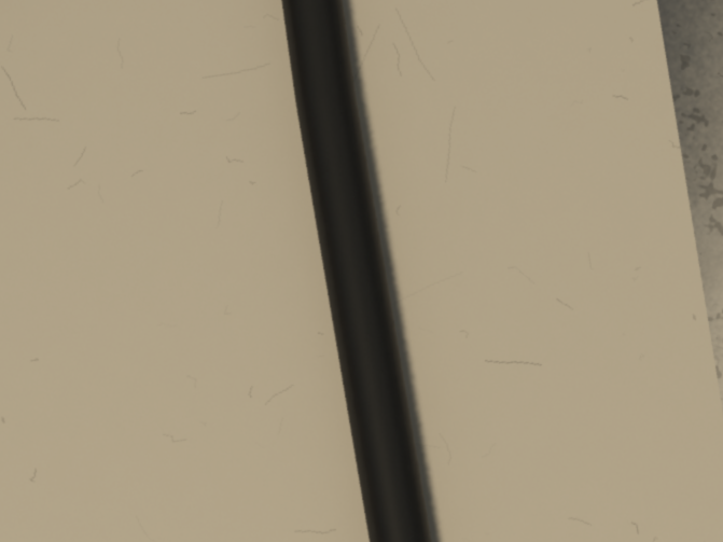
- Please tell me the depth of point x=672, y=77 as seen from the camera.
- 930 mm
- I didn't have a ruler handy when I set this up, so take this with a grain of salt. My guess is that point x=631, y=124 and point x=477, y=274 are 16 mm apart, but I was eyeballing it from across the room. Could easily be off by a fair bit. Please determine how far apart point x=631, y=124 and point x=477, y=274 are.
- 23 mm
